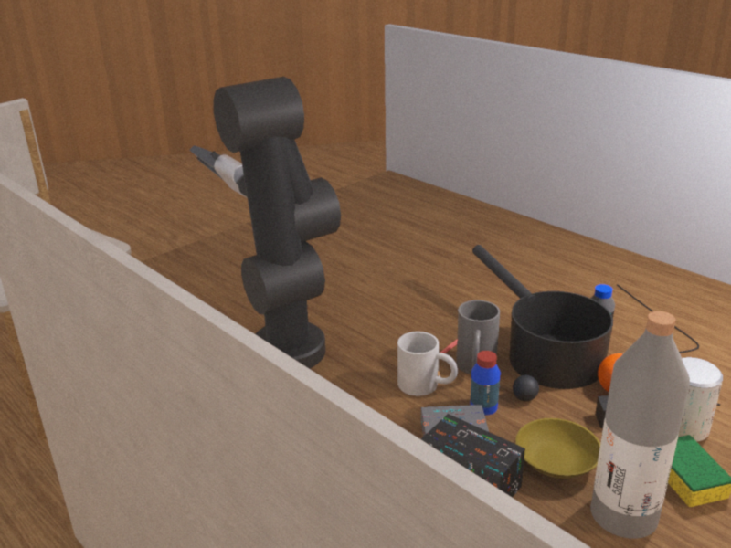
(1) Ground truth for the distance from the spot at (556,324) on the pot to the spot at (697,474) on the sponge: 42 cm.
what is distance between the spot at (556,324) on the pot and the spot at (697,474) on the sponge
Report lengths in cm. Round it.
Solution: The answer is 42 cm.
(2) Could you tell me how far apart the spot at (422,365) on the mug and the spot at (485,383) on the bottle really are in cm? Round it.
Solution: It comes to 11 cm.
